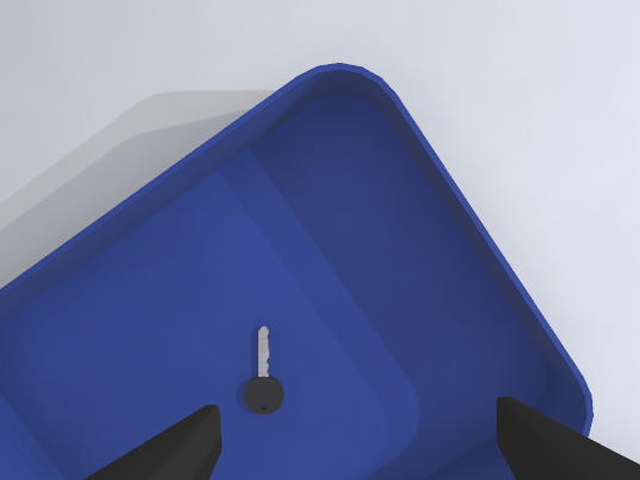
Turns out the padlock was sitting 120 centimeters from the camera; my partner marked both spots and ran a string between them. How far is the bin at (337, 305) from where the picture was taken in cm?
29.5 centimeters
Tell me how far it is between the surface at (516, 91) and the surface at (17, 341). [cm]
32.3 centimeters
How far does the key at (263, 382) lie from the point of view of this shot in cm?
29.8 centimeters
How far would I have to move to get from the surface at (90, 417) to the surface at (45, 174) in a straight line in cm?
14.6 centimeters
